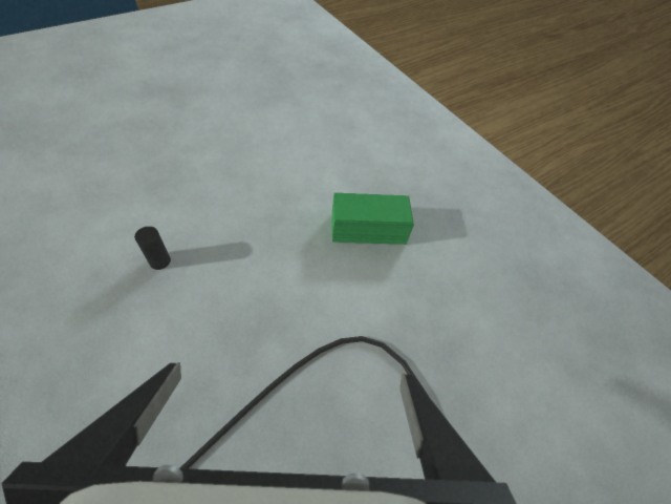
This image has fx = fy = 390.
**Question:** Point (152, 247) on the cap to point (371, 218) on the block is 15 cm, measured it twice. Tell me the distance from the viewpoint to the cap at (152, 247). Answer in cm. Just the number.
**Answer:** 25.8

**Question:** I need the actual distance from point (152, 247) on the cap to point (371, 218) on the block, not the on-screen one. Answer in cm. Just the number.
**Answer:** 15

